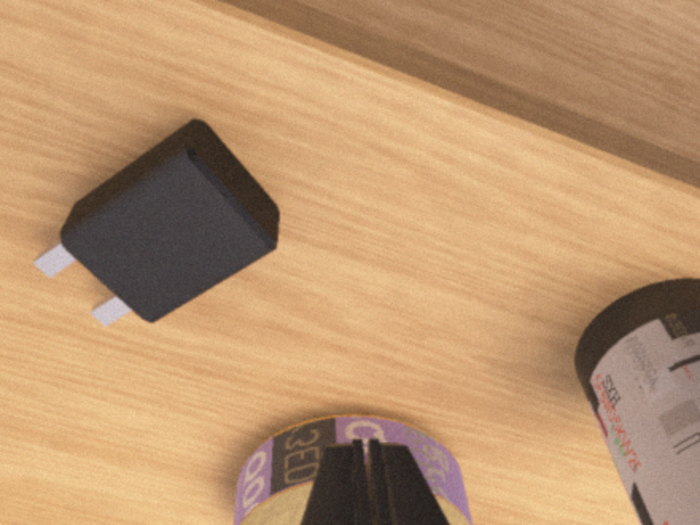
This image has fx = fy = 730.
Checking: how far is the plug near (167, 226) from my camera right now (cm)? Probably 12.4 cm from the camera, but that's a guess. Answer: about 18.2 cm
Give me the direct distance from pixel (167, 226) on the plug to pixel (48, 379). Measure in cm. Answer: about 9.5 cm
